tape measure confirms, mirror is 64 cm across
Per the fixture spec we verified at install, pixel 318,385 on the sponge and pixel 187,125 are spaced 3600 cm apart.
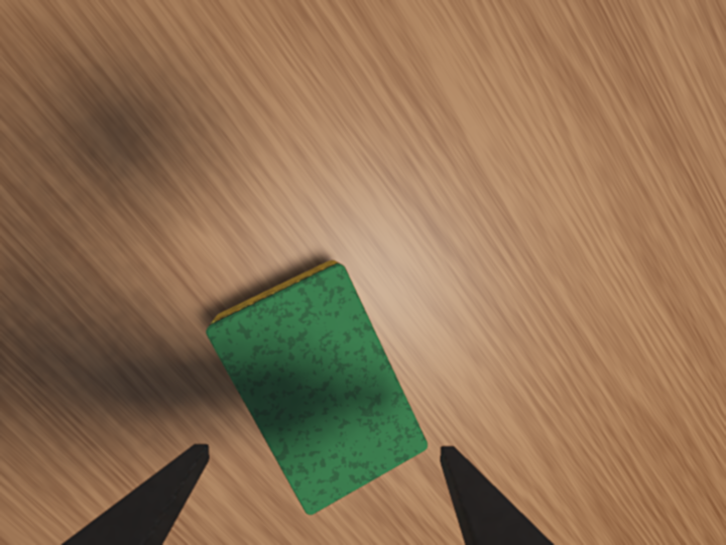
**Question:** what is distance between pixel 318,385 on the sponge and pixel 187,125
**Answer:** 3600 cm can't be right. It looks like about 13 cm.

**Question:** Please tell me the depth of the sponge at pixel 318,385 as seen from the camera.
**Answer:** Roughly 17 cm

